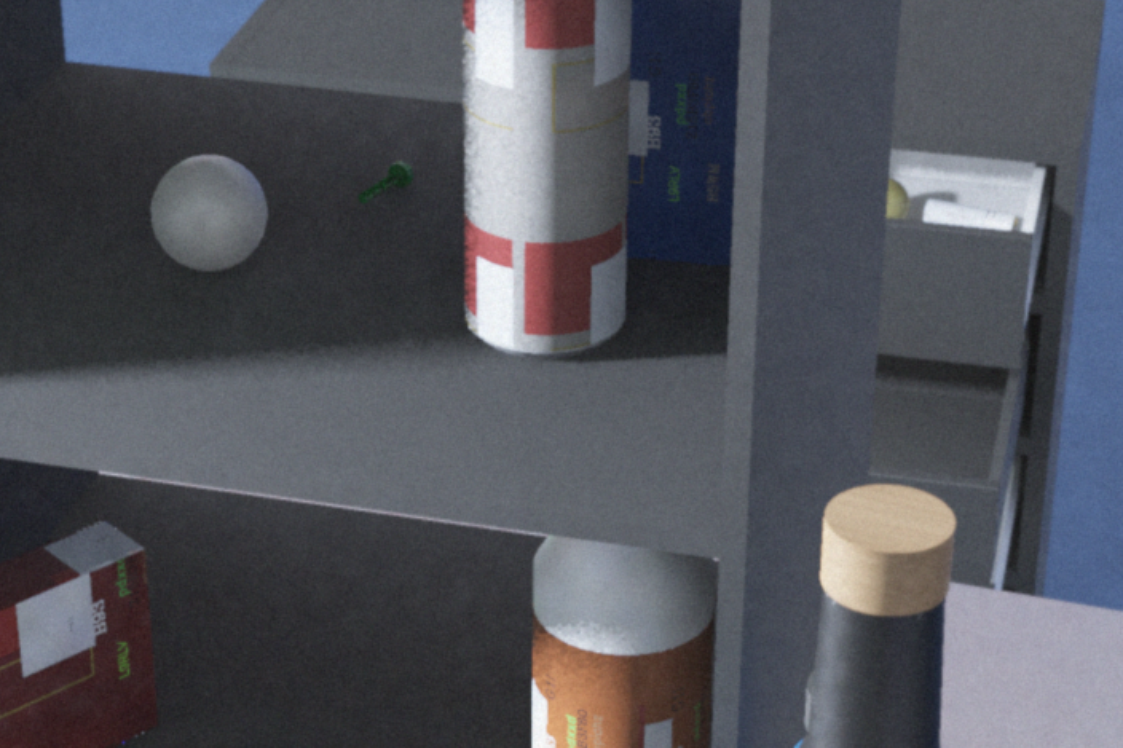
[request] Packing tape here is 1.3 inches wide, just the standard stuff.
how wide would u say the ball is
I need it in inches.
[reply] 1.5 inches
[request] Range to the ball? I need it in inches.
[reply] 38.3 inches
